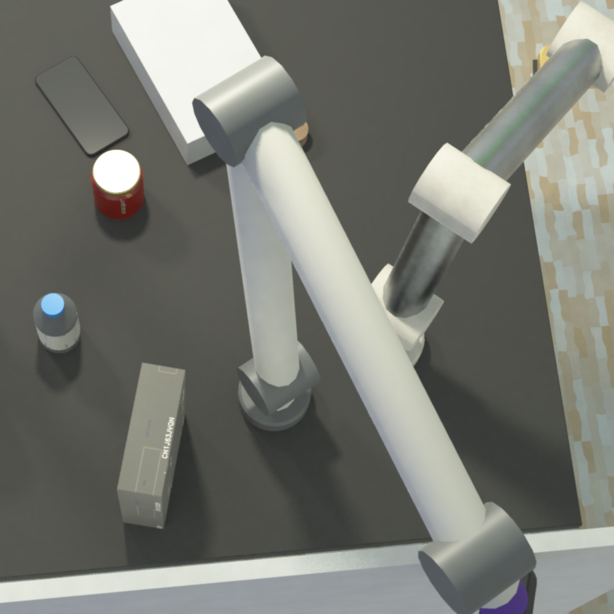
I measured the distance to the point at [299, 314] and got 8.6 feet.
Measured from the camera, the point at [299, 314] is 8.6 feet away.
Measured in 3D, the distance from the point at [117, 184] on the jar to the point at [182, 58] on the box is 0.9 feet.
